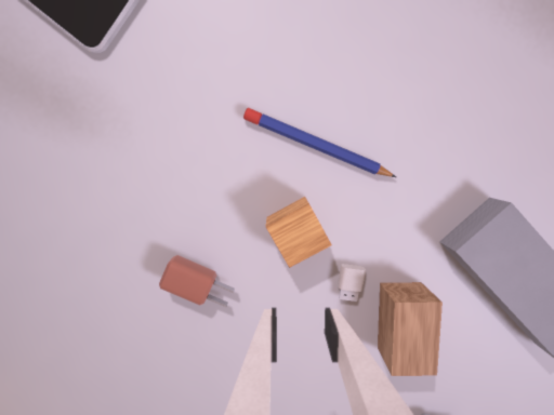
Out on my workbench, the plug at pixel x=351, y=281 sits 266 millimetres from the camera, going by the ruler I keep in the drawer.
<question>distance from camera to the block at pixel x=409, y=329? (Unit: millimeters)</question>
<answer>245 millimetres</answer>
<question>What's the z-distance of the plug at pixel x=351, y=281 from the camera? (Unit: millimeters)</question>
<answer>266 millimetres</answer>
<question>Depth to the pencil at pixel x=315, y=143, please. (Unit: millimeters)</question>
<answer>249 millimetres</answer>
